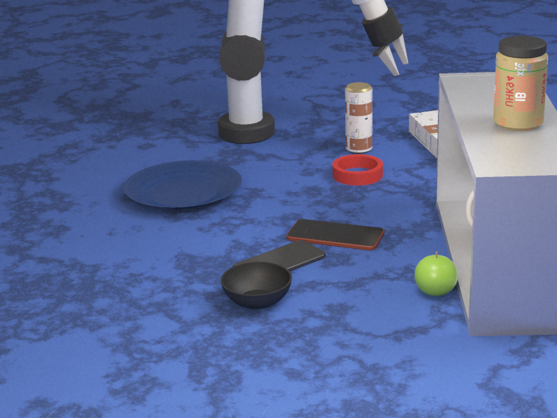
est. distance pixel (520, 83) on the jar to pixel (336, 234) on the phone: 44 centimeters
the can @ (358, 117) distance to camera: 216 centimeters
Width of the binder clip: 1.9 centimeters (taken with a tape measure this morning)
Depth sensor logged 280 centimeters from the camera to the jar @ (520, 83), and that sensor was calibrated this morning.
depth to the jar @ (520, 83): 280 centimeters
